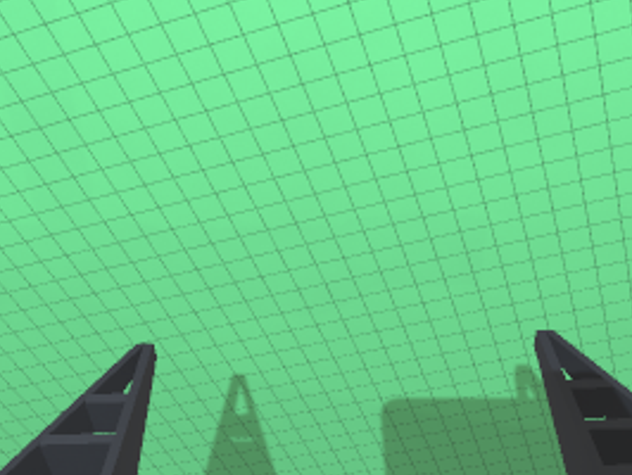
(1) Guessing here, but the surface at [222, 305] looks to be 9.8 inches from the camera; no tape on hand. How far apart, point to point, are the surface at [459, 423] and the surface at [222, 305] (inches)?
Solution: 3.7 inches
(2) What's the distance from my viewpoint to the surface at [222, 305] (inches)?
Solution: 8.4 inches
